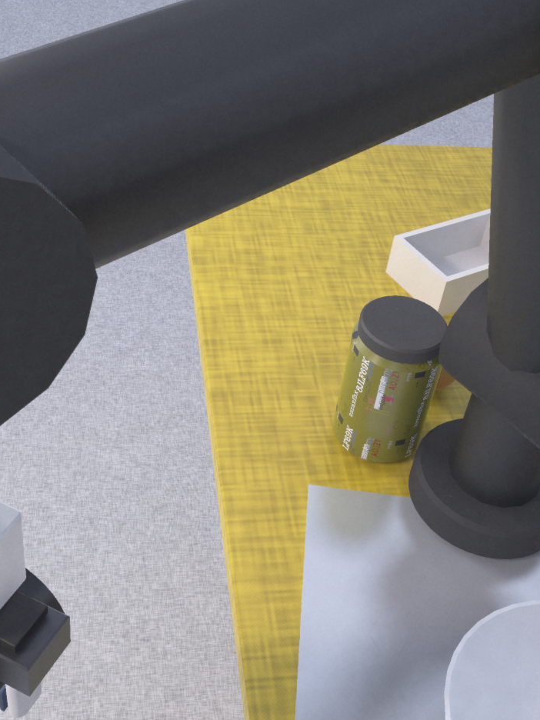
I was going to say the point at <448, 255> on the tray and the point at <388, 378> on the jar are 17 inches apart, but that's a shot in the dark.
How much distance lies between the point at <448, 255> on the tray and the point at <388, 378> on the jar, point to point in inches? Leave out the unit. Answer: 14.3
